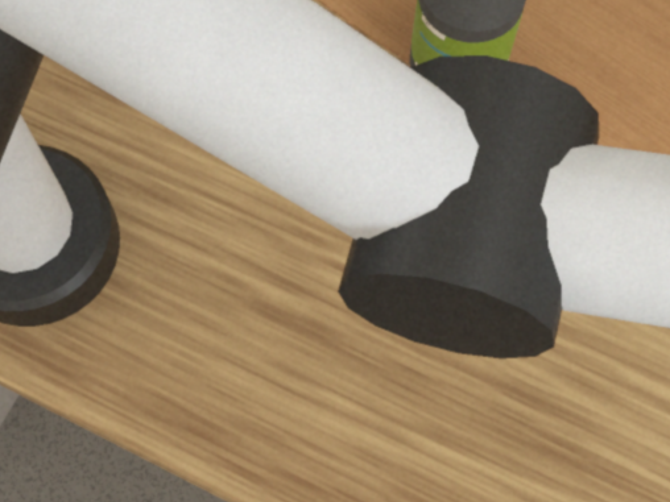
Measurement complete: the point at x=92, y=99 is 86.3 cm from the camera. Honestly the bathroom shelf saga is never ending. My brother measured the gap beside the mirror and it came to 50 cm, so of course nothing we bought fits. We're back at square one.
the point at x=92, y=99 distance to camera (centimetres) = 86.3
